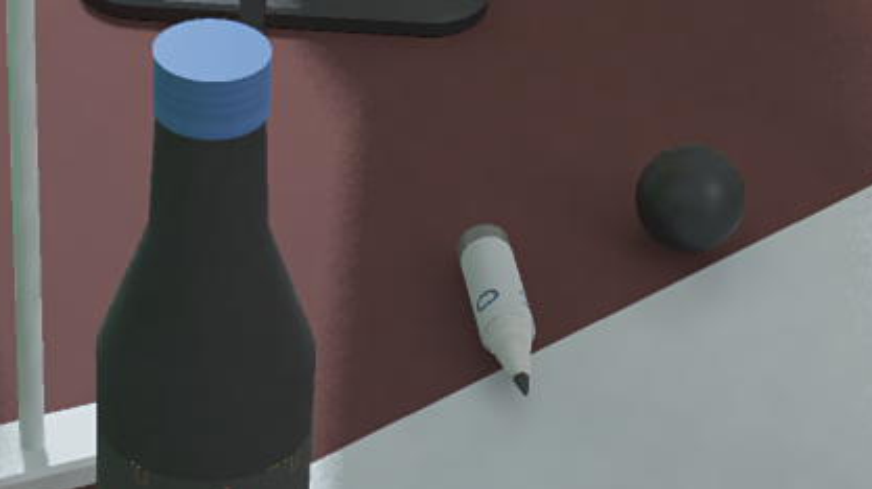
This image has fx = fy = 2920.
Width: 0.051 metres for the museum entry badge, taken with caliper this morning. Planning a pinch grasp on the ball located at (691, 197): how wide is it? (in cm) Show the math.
Distance from the camera ≈ 105.2 cm
Endpoints: (636, 197), (745, 197)
Apparent size = 745 − 636 = 109 px
Actual size = distance from the camera × apparent size ÷ focal length = 105.2 × 109 ÷ 2920 = 3.9 cm
